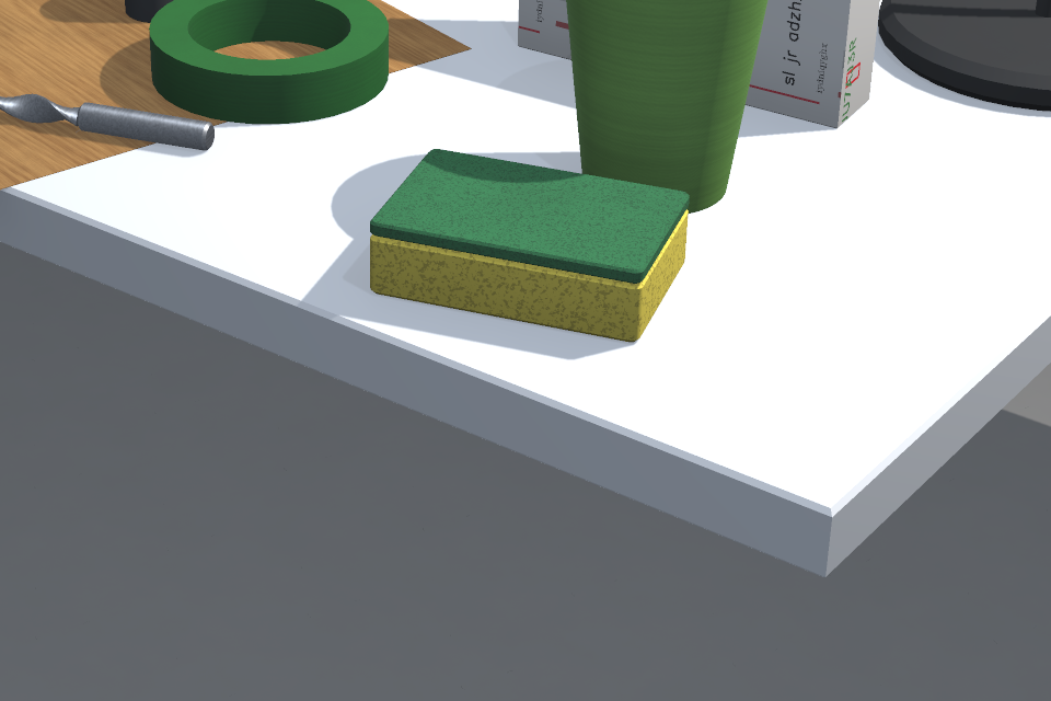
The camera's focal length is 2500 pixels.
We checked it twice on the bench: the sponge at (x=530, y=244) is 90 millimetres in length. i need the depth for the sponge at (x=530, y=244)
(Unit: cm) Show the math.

True size = 9.0 cm (given)
Edges: (373, 217), (678, 270)
Apparent size = √((678 − 373)² + (270 − 217)²) = 310 px
Depth = focal length × true size / apparent size = 2500 × 9.0 / 310 = 72.6 cm
